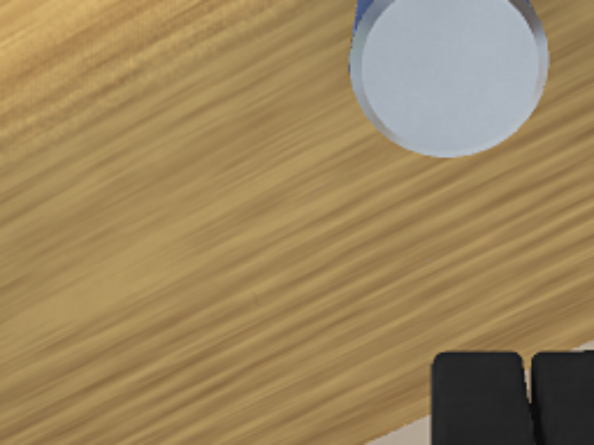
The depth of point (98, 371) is 51 cm.
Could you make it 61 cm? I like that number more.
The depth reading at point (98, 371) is 51 cm.
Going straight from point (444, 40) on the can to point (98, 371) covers 30 cm.
